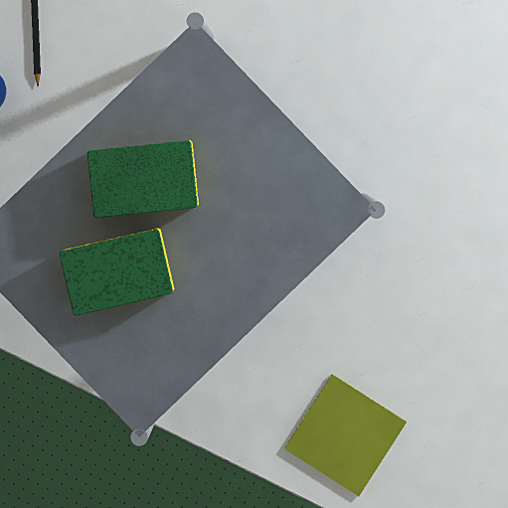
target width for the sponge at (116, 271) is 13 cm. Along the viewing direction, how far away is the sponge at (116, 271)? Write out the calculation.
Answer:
True size ≈ 6.7 cm
Endpoints: (109, 239), (124, 304)
Size in pixels = sqrt((124 - 109)^2 + (304 - 239)^2) = 67 px
Focal length ≈ 1820 px
Distance = focal length * true size / size in pixels = 1820 * 6.7 / 67 = 182.0 cm
